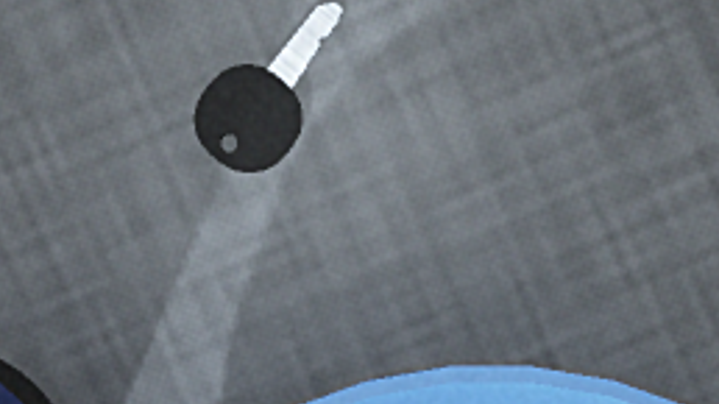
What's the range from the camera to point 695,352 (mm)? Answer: 254 mm
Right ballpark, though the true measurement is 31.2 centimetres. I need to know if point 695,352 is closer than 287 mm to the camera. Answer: no
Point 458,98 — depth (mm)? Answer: 309 mm
